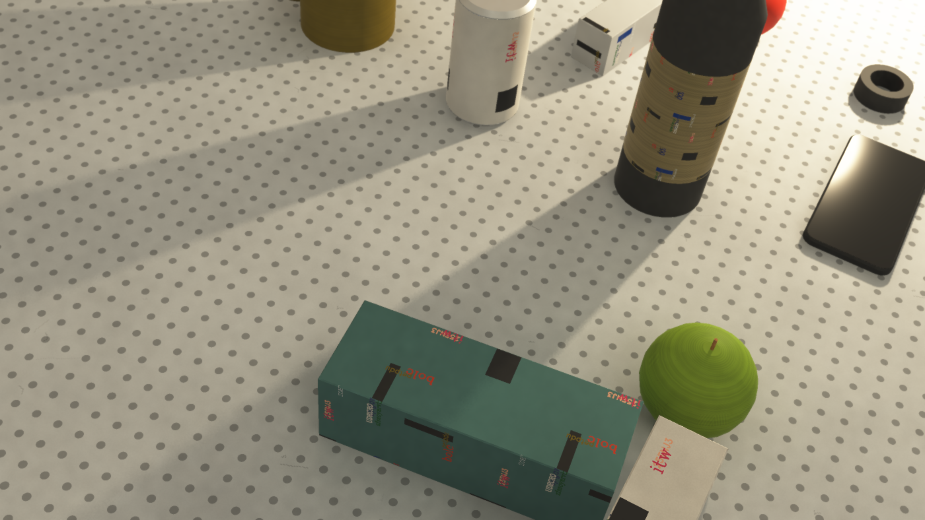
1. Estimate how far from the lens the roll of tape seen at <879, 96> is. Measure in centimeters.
Approx. 99.4 centimeters
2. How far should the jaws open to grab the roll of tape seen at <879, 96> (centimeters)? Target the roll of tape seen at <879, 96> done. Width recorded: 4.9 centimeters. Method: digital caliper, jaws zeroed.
4.9 centimeters
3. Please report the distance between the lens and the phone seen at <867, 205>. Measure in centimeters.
Approx. 91.6 centimeters
